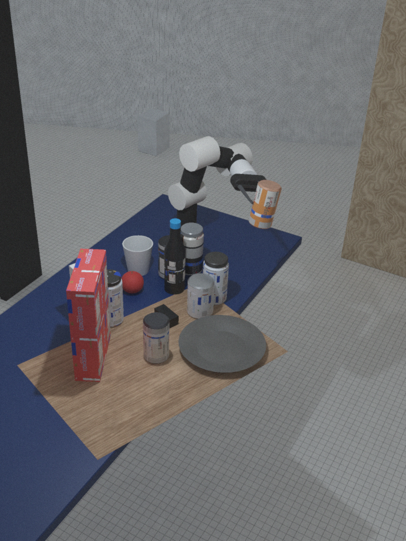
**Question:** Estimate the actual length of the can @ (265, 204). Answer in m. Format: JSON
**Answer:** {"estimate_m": 0.13}

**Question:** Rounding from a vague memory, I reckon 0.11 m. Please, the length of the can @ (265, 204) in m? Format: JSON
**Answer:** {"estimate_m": 0.13}

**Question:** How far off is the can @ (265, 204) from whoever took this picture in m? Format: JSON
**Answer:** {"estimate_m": 1.84}

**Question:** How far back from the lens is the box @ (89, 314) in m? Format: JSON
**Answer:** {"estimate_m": 1.57}

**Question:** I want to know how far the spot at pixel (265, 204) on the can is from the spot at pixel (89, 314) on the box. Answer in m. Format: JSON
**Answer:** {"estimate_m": 0.58}

